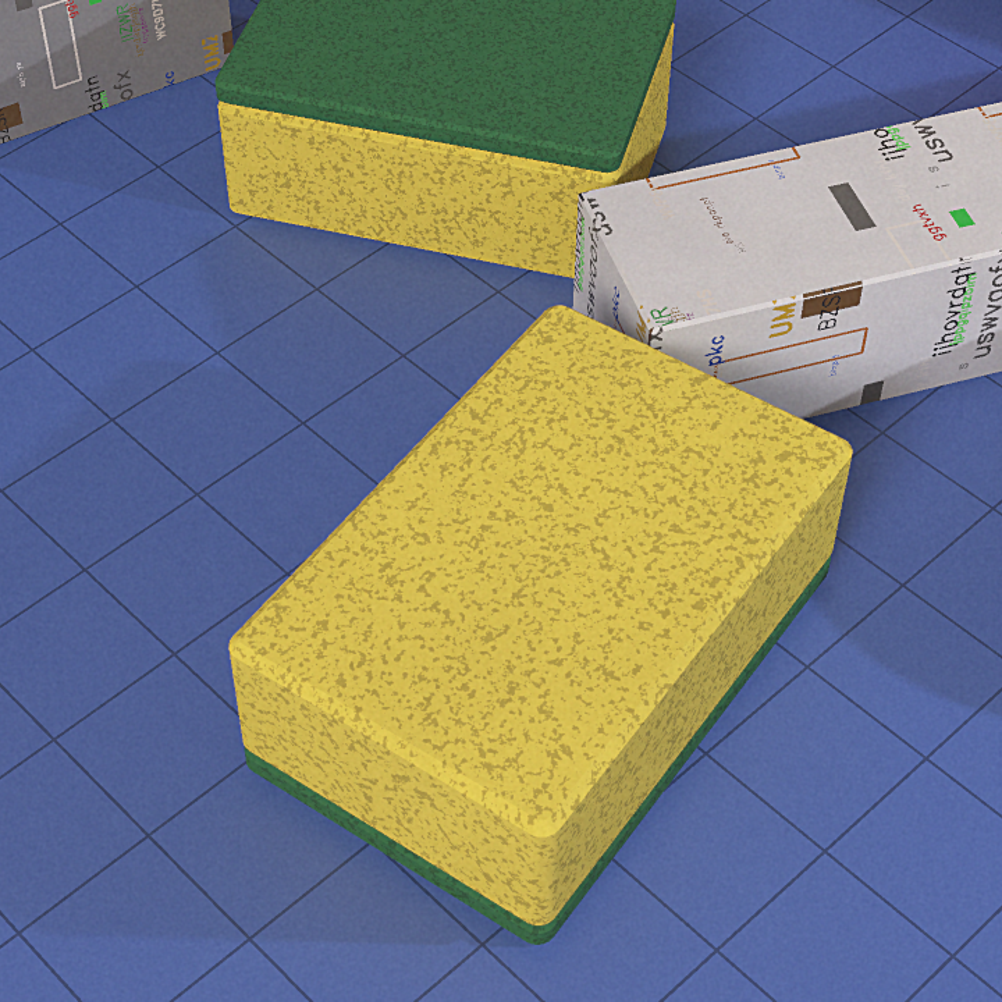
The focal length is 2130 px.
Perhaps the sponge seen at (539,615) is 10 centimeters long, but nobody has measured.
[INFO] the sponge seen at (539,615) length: 11.2 centimeters.
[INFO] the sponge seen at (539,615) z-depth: 37.7 centimeters.
